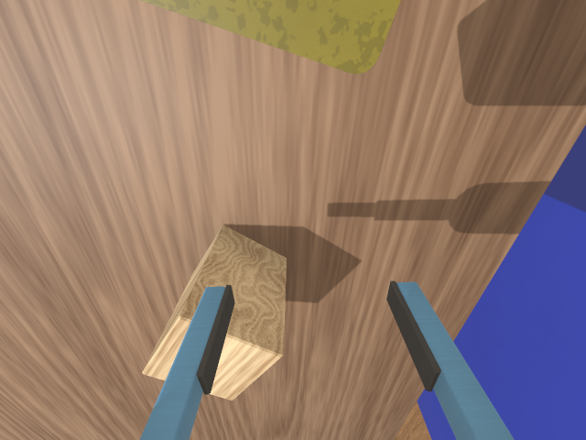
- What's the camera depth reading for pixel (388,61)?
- 12.5 centimetres
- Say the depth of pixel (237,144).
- 14.7 centimetres
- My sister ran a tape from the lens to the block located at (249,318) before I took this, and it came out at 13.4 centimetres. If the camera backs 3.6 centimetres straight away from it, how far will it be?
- 17 centimetres
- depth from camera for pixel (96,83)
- 13.7 centimetres
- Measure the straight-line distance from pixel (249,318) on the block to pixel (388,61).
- 16.1 centimetres
